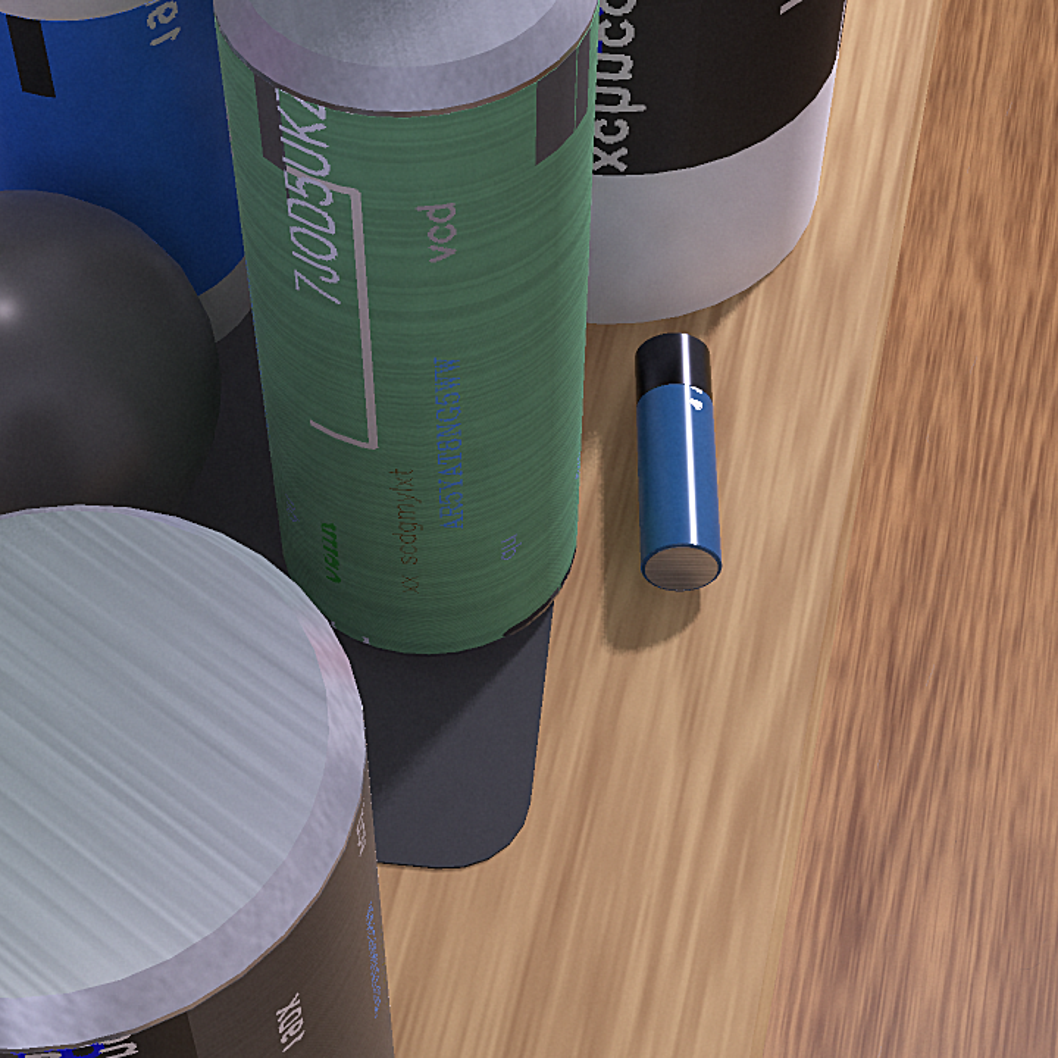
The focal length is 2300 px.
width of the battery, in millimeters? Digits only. 14
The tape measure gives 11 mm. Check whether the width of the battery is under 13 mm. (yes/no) Yes.
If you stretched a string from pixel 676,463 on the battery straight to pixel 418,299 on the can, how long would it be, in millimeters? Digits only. 79
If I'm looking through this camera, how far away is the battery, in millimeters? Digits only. 330
